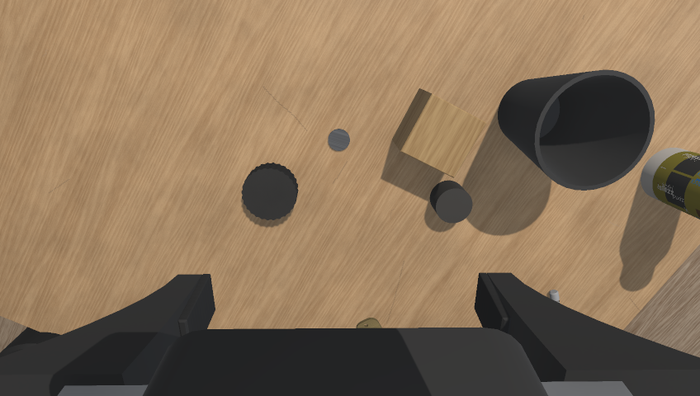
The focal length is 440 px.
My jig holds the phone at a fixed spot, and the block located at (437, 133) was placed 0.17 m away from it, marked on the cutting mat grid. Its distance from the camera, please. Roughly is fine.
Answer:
0.17 m.
